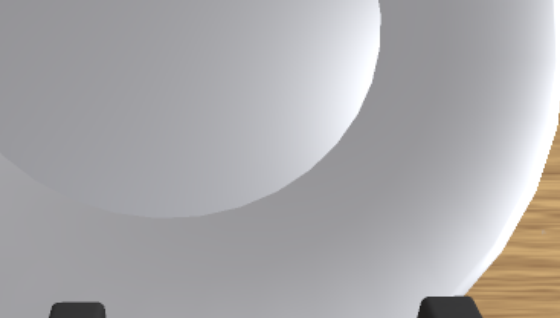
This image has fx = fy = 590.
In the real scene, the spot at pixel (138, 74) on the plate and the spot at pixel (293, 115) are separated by 5.1 cm, point to point.
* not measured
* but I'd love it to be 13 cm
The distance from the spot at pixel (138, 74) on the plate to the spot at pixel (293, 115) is 5.1 cm.
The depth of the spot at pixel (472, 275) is 16.7 cm.
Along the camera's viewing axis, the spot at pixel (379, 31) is 20.2 cm out.
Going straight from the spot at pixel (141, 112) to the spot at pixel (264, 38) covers 4.8 cm.
